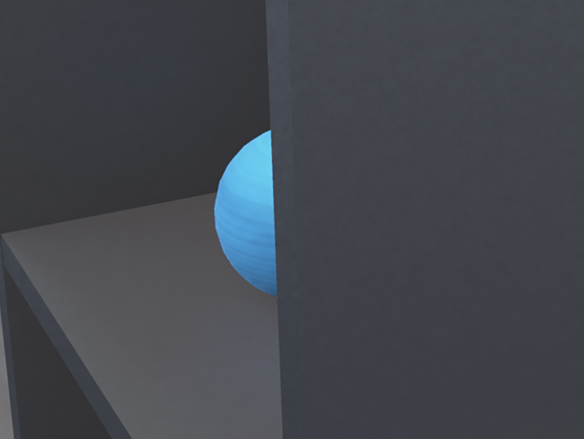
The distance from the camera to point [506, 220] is 0.422m.
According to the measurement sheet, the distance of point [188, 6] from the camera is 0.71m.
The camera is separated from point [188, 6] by 0.71m.
